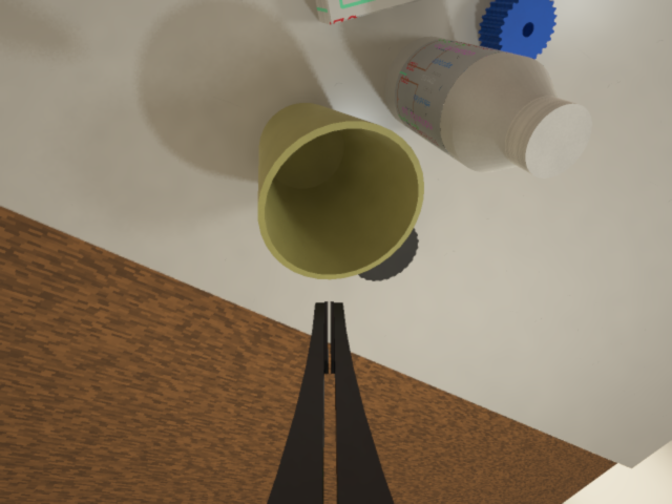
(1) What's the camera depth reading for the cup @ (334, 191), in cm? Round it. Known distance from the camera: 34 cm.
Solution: It's 34 cm away.
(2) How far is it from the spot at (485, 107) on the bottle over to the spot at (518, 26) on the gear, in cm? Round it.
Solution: It comes to 13 cm.
